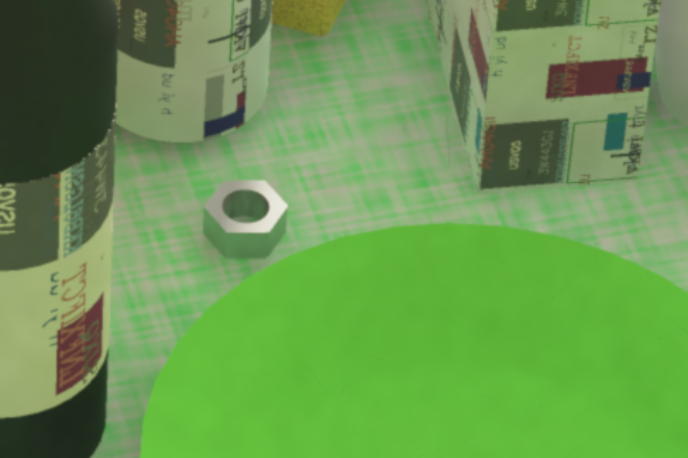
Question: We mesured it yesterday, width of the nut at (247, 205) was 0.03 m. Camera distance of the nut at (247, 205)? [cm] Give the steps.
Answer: True span = 3.0 cm (from the question)
Endpoints: (203, 219), (285, 219)
Span in the image = 285 − 203 = 82 px
Focal length ≈ 5110 px
Distance = focal length × true span ÷ span in the image = 5110 × 3.0 ÷ 82 = 187.0 cm
